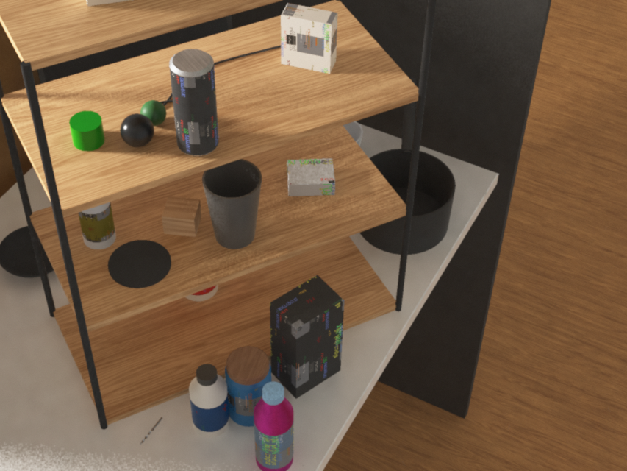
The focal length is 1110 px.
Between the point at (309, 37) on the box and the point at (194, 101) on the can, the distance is 0.23 meters.
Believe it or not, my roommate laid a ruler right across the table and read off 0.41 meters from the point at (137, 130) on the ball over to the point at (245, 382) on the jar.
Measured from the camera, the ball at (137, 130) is 1.37 meters away.
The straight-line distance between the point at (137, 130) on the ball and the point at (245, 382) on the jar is 0.41 meters.
